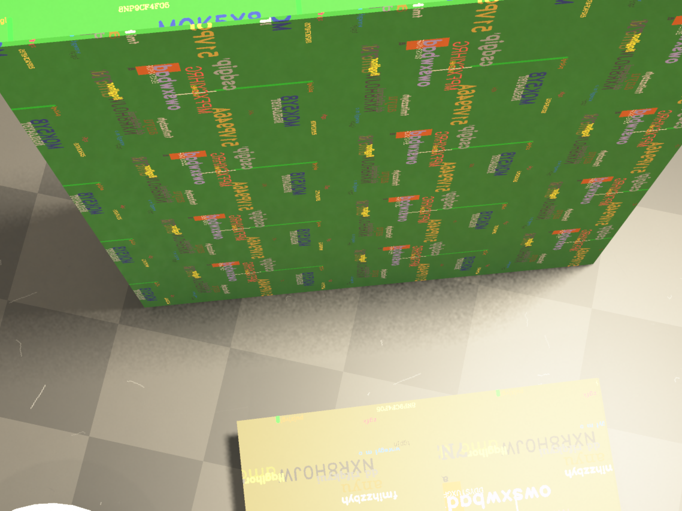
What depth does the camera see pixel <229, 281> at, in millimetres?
550

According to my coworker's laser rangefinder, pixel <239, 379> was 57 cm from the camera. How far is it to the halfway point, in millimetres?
285

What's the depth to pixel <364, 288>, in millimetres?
580

